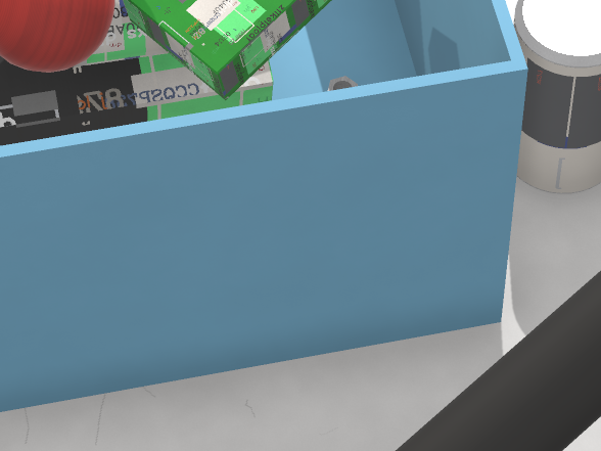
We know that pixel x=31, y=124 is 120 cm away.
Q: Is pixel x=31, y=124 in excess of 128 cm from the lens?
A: no
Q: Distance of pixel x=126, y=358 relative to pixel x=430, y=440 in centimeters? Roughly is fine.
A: approximately 28 cm
